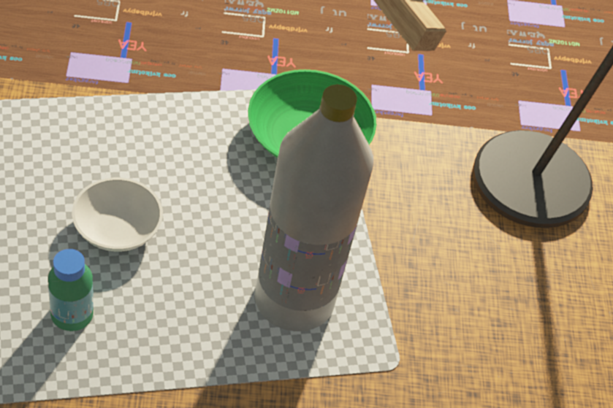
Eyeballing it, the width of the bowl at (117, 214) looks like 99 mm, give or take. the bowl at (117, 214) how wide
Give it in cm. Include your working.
Depth ≈ 126.8 cm
Edge pixels: (72, 214), (162, 214)
Apparent size = 162 − 72 = 90 px
Focal length ≈ 1160 px
Actual size = depth × apparent size / focal length = 126.8 × 90 / 1160 = 9.8 cm
